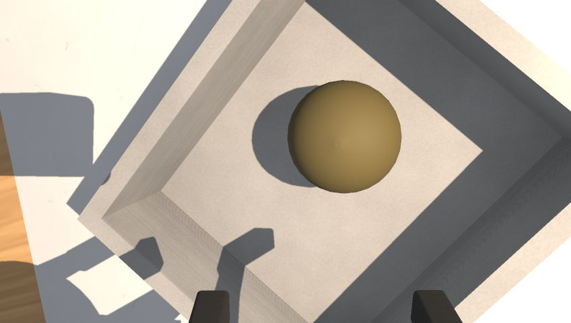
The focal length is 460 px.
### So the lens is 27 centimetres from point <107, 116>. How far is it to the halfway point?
13.5 centimetres

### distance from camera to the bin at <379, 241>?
about 24.3 centimetres

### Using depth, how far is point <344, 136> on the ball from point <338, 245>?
about 8.4 centimetres

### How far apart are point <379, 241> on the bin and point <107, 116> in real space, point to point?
about 17.2 centimetres

